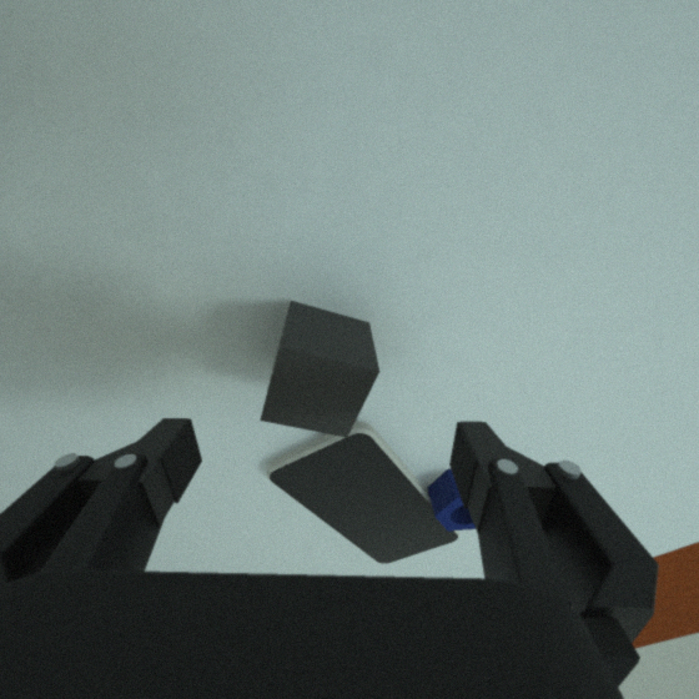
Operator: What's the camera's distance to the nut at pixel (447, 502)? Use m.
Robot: around 0.2 metres
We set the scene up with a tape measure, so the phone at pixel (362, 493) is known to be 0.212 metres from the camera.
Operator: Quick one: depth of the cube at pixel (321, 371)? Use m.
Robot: around 0.118 metres
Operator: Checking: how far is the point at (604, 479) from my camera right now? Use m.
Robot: around 0.232 metres
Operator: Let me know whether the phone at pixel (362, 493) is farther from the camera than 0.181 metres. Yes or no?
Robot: yes
